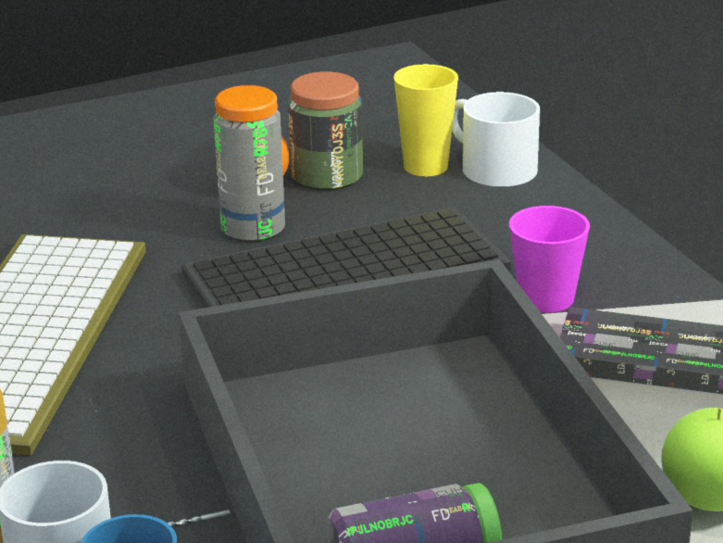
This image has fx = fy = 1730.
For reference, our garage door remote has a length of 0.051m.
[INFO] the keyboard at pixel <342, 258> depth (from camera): 1.7m
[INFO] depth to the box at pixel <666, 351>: 1.5m
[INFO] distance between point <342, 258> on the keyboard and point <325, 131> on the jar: 0.2m
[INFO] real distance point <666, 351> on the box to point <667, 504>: 0.3m
